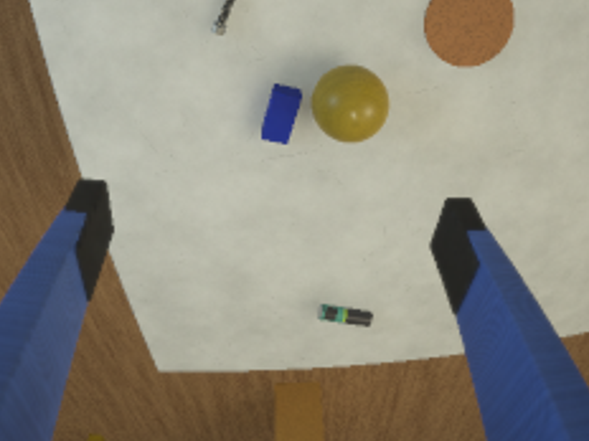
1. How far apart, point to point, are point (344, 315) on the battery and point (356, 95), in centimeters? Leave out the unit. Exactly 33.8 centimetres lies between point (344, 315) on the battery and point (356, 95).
33.8
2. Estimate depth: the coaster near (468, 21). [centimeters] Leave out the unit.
39.7
